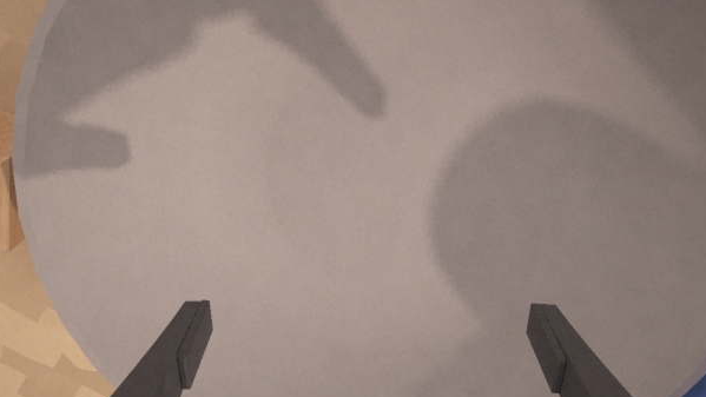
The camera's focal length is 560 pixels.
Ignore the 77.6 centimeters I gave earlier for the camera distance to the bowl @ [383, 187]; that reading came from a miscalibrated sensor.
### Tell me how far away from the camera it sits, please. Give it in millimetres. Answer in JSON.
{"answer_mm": 184}

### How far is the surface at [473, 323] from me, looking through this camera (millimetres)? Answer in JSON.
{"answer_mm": 197}

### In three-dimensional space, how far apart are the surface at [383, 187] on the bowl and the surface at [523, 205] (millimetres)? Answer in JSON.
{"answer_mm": 46}

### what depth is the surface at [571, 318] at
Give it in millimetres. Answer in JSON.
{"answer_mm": 182}

